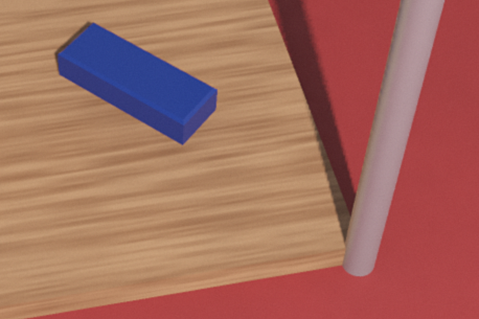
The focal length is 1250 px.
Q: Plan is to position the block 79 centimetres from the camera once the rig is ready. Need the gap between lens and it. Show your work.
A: True size: about 6.3 cm
Opposite edges: (70, 43), (205, 120)
Apparent size = sqrt((205 - 70)^2 + (120 - 43)^2) = 155 px
Distance = focal length * true size / apparent size = 1250 * 6.3 / 155 = 50.8 cm
